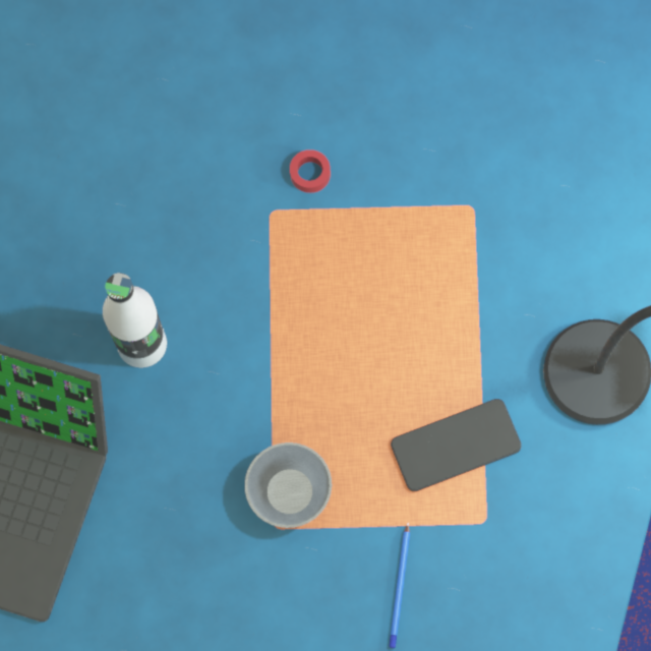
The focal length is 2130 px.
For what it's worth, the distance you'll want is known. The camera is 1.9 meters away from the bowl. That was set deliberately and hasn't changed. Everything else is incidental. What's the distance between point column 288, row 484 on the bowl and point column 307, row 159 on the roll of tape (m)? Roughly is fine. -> about 0.3 meters
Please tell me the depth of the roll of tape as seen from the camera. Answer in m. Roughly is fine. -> about 2 meters
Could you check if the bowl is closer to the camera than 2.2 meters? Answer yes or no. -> yes
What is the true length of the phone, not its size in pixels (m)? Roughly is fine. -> about 0.1 meters
